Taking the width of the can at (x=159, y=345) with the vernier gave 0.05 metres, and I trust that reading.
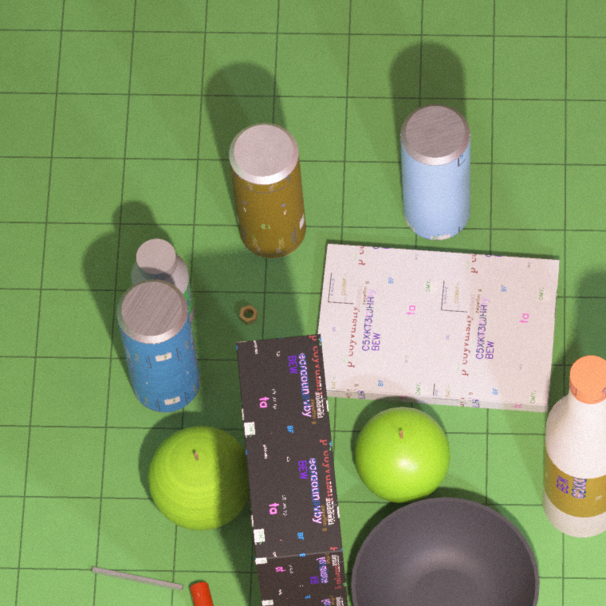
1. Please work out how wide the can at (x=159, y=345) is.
0.05 metres
